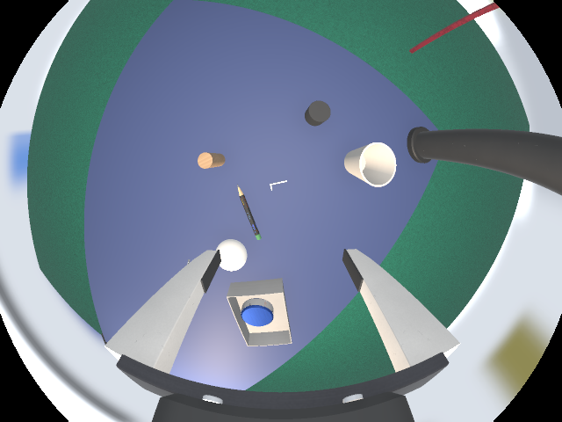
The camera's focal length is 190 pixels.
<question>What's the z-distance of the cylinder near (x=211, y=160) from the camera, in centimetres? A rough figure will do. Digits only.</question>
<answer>27</answer>
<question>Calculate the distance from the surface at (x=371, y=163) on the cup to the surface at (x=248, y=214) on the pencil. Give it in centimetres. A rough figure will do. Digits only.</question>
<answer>27</answer>
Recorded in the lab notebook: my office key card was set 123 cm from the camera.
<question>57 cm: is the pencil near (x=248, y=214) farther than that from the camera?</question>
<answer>nope</answer>
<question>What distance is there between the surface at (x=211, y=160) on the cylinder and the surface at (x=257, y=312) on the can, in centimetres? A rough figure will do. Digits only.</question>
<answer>36</answer>
